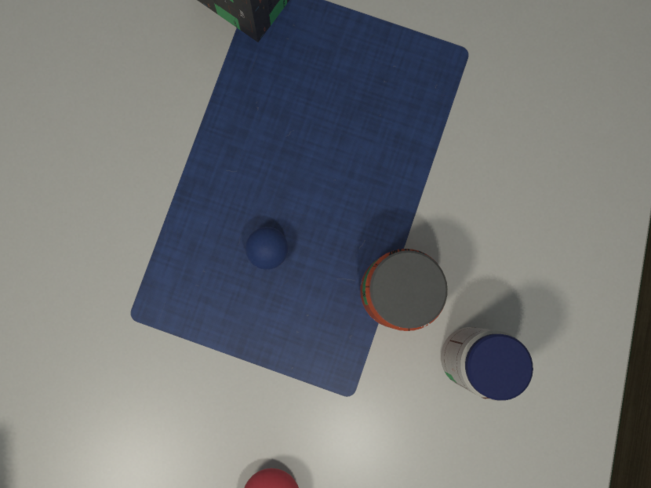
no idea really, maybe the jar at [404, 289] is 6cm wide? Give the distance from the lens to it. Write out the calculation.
True span ≈ 7.7 cm
Opposite edges: (362, 278), (445, 299)
Span in the image = sqrt((445 - 362)^2 + (299 - 278)^2) = 86 px
Focal length ≈ 780 px
Distance from the camera = focal length * true span / span in the image = 780 * 7.7 / 86 = 69.8 cm
